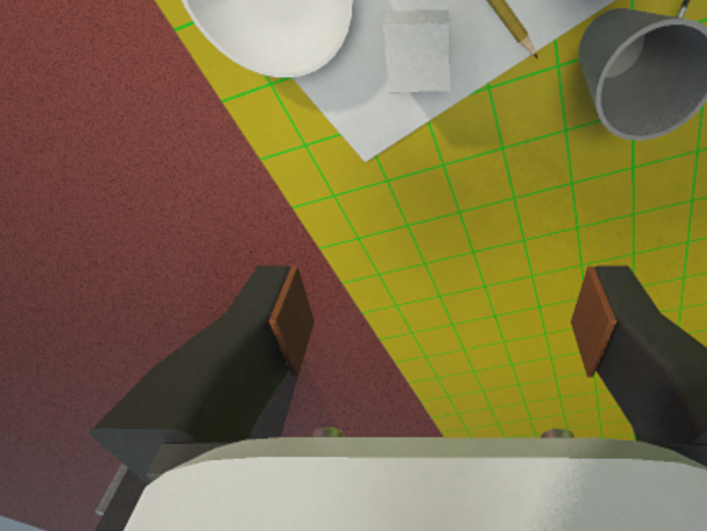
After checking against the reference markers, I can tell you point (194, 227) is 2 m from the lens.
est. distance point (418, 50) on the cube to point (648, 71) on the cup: 0.224 m
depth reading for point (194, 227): 2 m
